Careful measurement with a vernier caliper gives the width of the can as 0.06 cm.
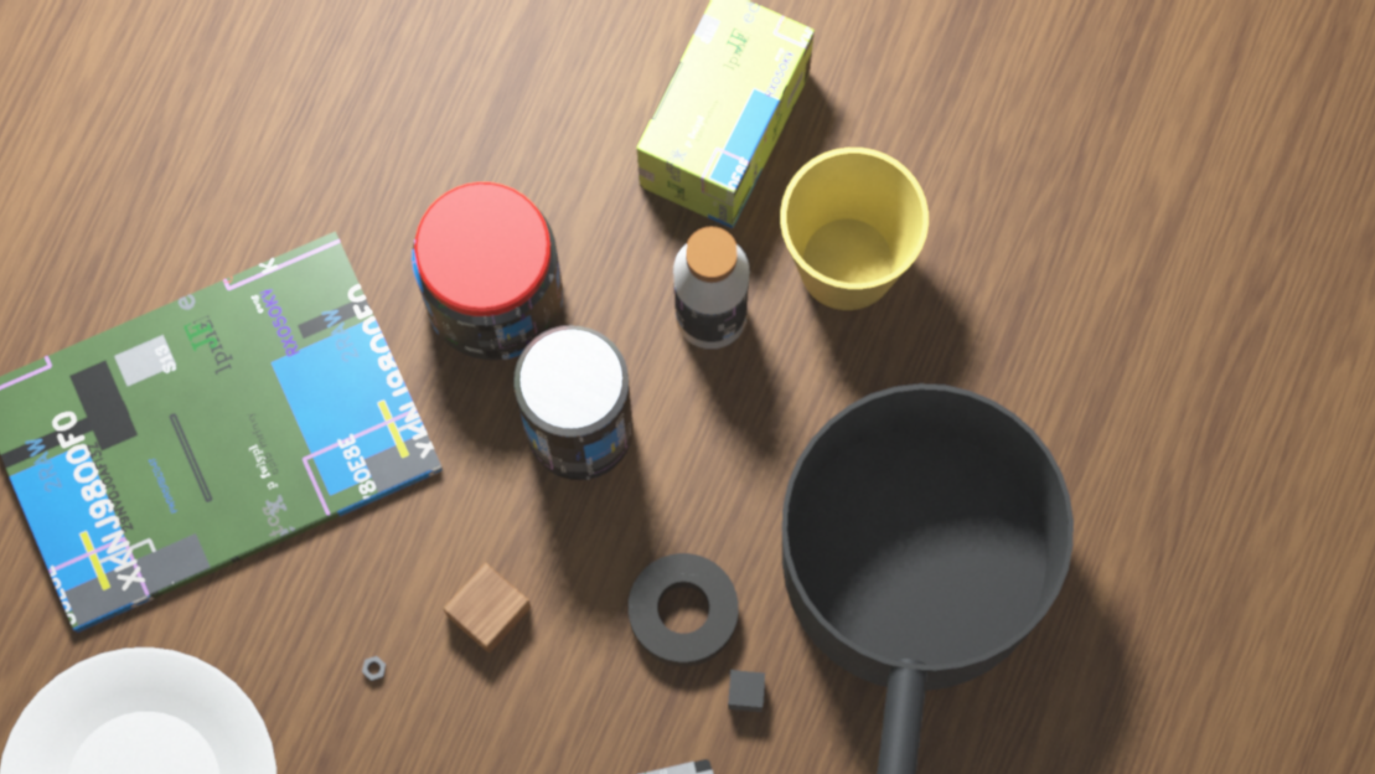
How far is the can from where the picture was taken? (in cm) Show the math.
0.06 cm can't be right, so I'll go by the picture.
True size: about 6.4 cm
Edge pixels: (519, 408), (630, 397)
Size in the image = sqrt((630 - 519)^2 + (408 - 397)^2) = 112 px
Focal length: about 2860 px
Depth = focal length * true size / size in the image = 2860 * 6.4 / 112 = 163.4 cm
